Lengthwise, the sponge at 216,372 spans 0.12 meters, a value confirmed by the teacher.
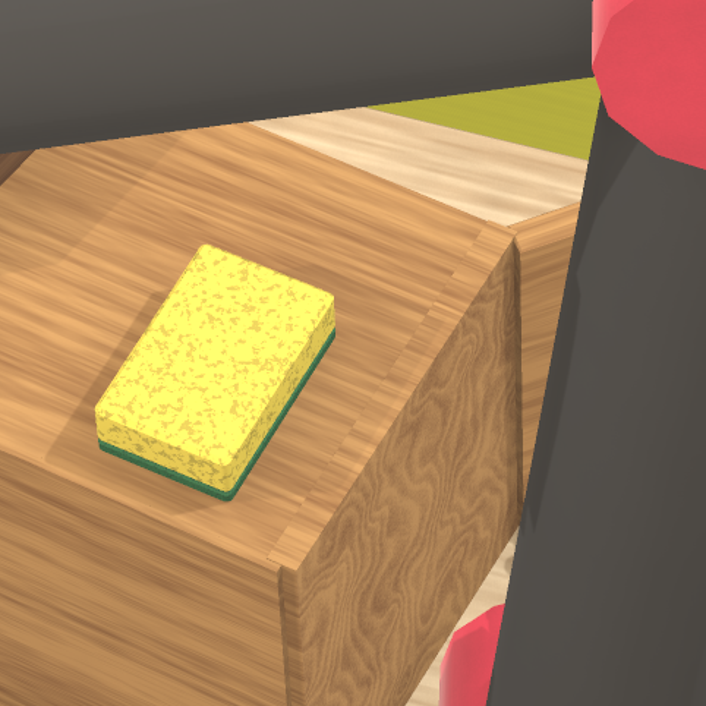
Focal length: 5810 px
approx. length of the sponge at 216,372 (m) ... 0.12
